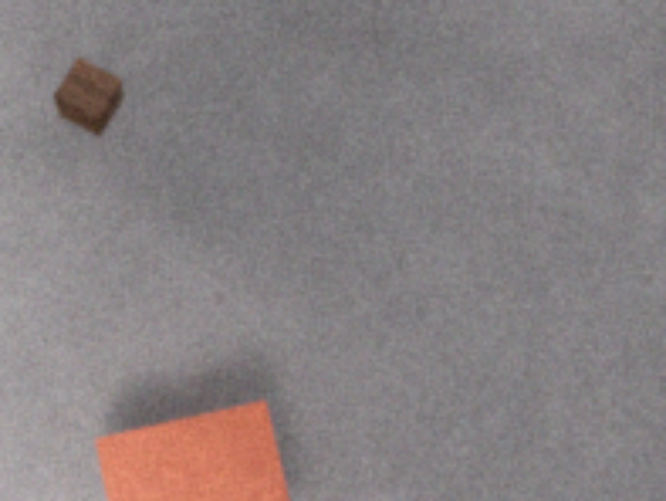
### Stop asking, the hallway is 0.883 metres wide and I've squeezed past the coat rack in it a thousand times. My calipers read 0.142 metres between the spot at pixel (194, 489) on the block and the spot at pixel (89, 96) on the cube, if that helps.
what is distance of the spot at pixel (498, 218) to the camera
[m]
0.336 metres

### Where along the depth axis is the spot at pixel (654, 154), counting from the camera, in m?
0.357 metres

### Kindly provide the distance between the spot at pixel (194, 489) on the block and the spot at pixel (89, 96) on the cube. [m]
0.142 metres

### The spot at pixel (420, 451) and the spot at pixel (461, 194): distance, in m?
0.098 metres

